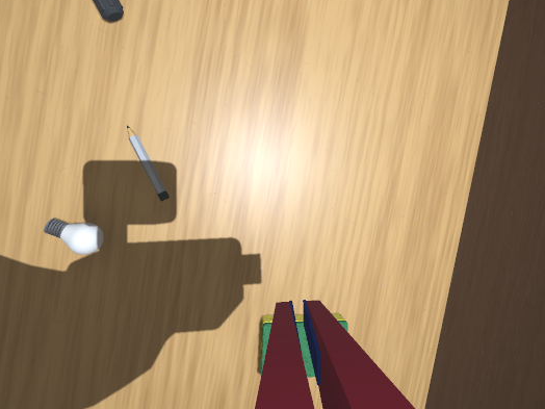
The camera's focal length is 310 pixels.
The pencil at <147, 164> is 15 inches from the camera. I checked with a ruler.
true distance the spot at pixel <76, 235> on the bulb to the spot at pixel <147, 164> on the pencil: 4.3 inches
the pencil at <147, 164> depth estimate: 15 inches
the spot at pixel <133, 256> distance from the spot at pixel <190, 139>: 6.5 inches
